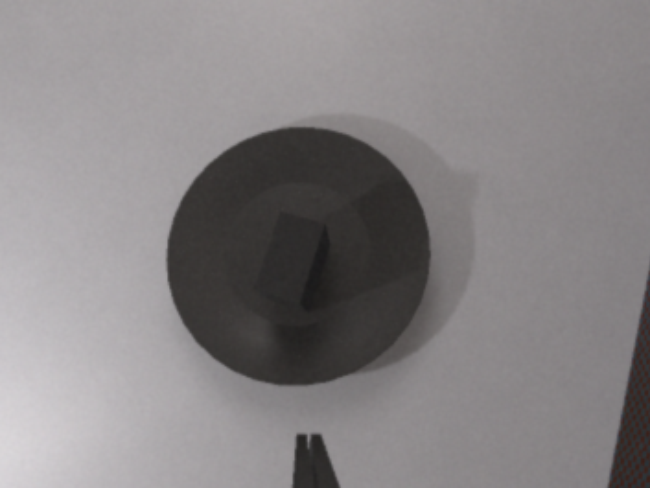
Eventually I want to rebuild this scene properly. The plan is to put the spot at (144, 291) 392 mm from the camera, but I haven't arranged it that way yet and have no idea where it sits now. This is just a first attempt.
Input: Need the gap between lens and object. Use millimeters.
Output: In camera coordinates, the spot at (144, 291) has a depth of 475 mm.
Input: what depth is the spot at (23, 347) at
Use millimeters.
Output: The range from the camera to the spot at (23, 347) is 468 mm.
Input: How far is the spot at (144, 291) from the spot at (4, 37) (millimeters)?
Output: A straight line from the spot at (144, 291) to the spot at (4, 37) would be 422 mm long.
